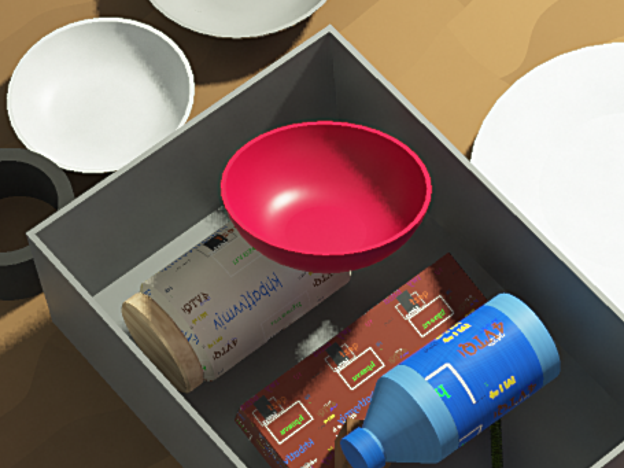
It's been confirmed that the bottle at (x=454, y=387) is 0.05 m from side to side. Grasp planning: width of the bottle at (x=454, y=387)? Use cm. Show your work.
Actual size ≈ 5.0 cm (from the question)
So the width is 5.0 cm.
